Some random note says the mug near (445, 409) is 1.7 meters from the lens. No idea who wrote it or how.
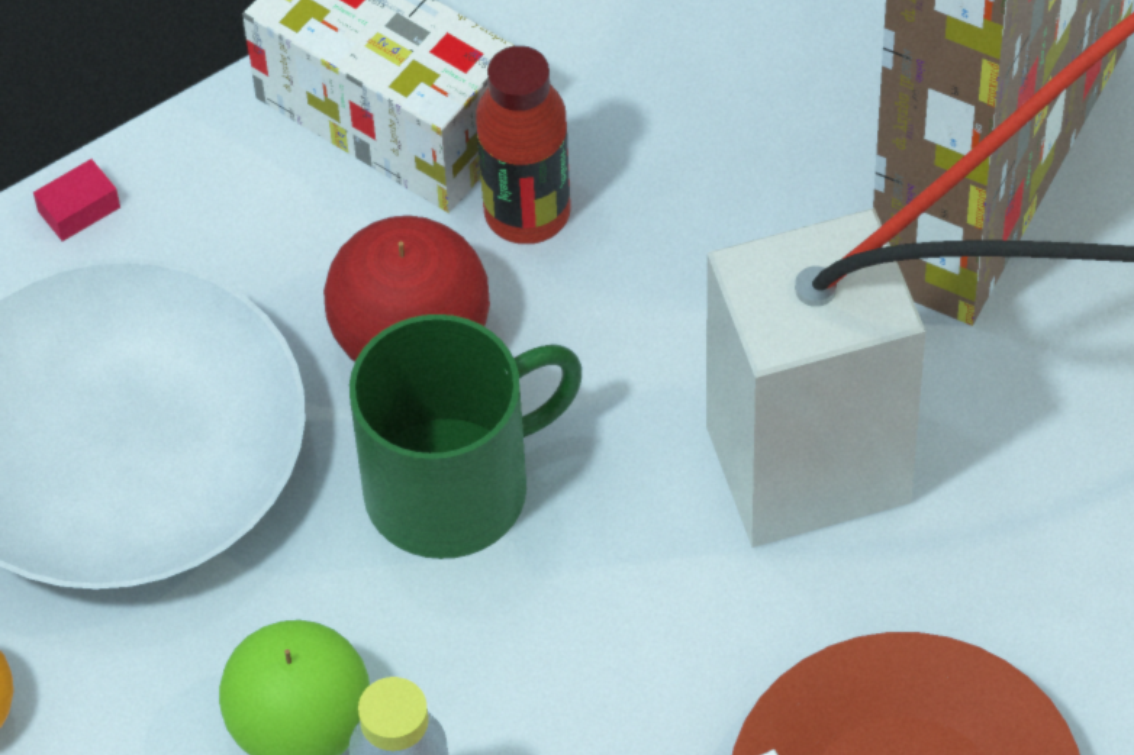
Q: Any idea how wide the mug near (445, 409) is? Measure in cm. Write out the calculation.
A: Depth ≈ 195.4 cm
Edge pixels: (350, 411), (524, 460)
Apparent size = sqrt((524 - 350)^2 + (460 - 411)^2) = 181 px
Focal length ≈ 4160 px
Actual size = depth * apparent size / focal length = 195.4 * 181 / 4160 = 8.5 cm
